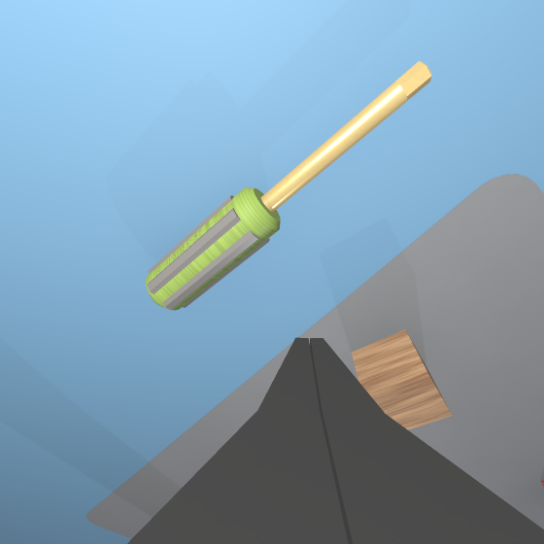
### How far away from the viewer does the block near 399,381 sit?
Around 0.16 m

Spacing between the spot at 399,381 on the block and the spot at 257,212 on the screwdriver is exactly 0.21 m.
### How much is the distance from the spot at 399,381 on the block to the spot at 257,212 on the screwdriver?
0.21 m

